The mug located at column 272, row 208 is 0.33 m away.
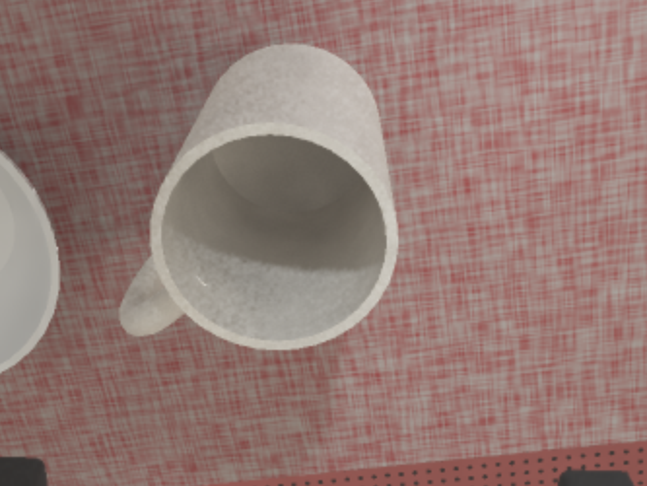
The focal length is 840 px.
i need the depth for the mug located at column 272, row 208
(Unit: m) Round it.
0.33 m

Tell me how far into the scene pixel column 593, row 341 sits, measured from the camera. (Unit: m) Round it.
0.36 m

